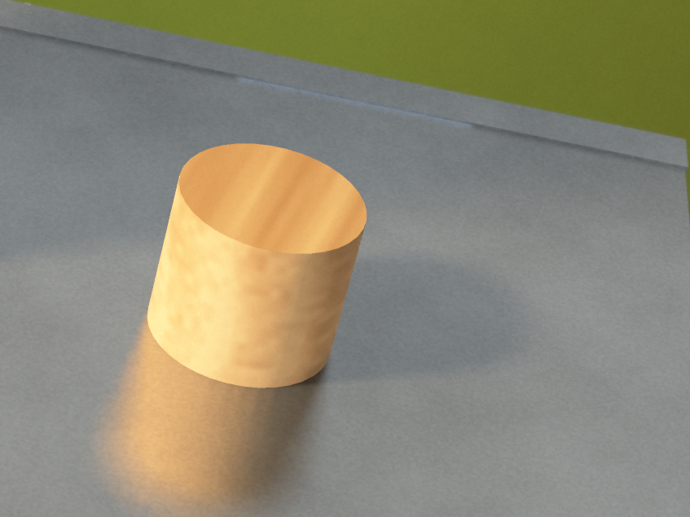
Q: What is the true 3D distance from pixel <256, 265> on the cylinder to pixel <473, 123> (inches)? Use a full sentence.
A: The vector from pixel <256, 265> on the cylinder to pixel <473, 123> has a length of 4.4 inches.
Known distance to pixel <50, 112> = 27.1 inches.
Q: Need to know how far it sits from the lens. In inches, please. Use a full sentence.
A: The camera is separated from pixel <50, 112> by 27.1 inches.
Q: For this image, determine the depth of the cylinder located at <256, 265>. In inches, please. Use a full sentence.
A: Along the camera's viewing axis, the cylinder located at <256, 265> is 24.3 inches out.
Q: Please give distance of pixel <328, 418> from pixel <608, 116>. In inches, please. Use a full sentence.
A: Between pixel <328, 418> and pixel <608, 116>, the distance is 24.6 inches.
